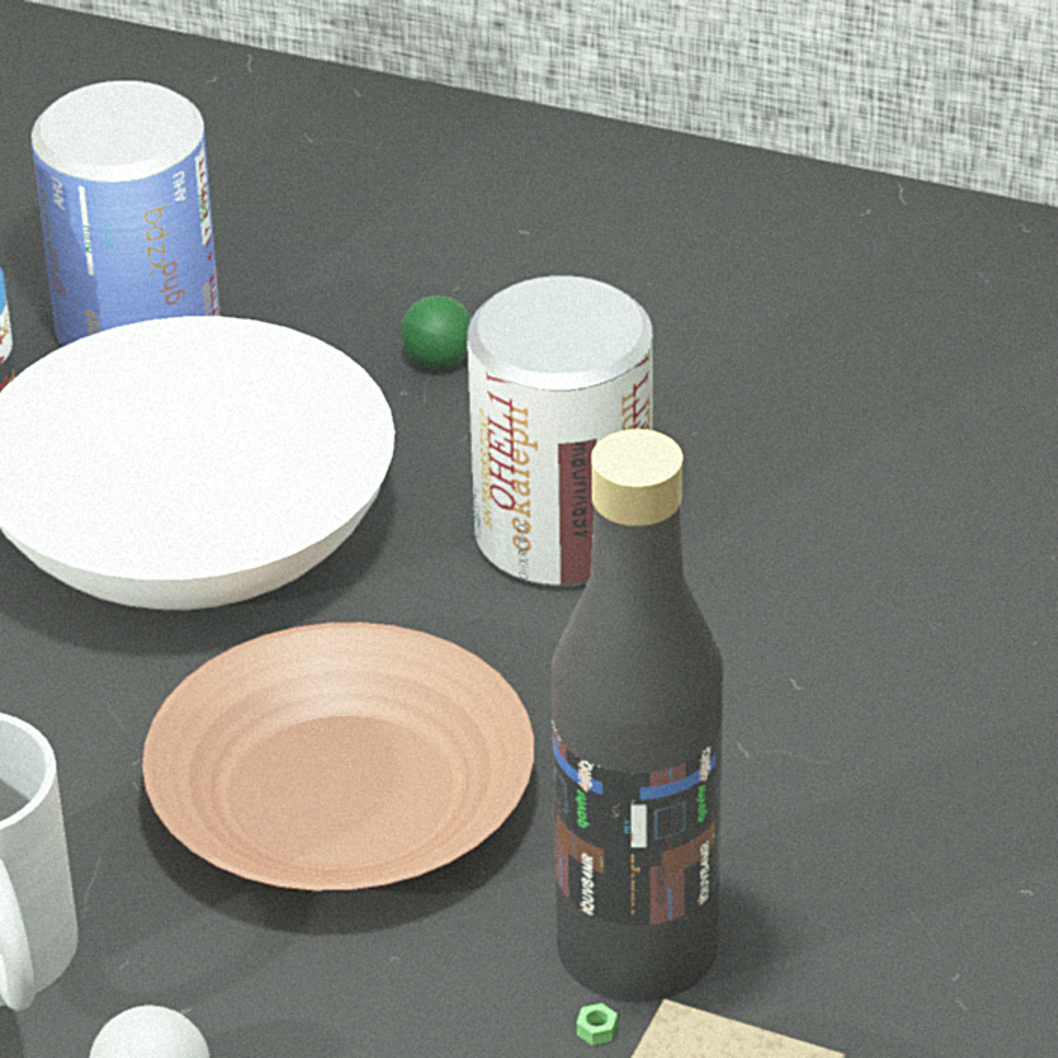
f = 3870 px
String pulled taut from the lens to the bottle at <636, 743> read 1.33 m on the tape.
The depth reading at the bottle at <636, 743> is 1.33 m.
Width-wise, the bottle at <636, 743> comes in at 0.06 m.
